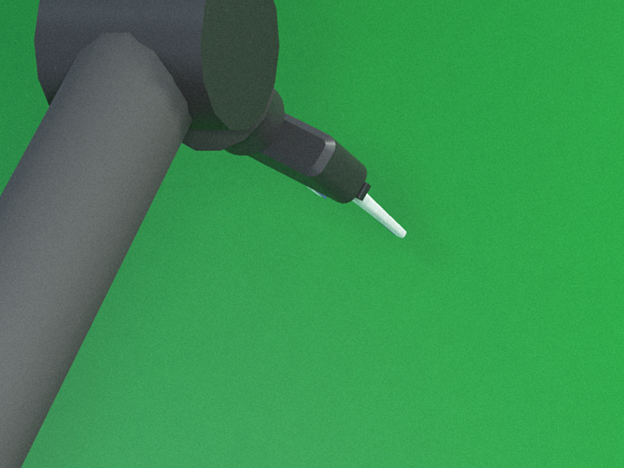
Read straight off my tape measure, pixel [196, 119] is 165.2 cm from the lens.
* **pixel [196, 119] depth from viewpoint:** 165.2 cm
